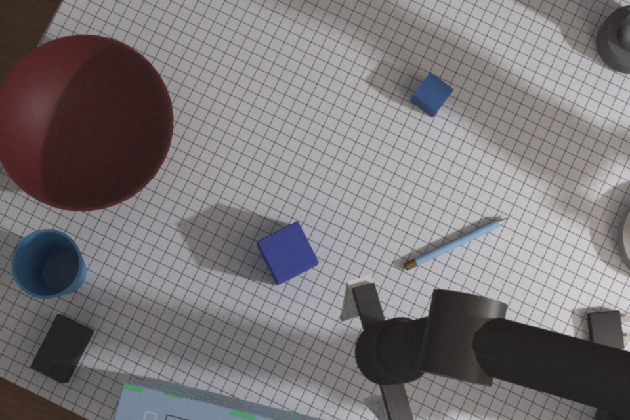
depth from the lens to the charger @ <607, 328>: 1.34 metres
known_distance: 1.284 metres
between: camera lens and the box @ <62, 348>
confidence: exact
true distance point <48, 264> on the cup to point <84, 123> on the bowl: 0.166 metres
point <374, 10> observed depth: 1.392 metres
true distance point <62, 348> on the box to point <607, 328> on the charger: 0.603 metres
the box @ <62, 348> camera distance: 1.284 metres
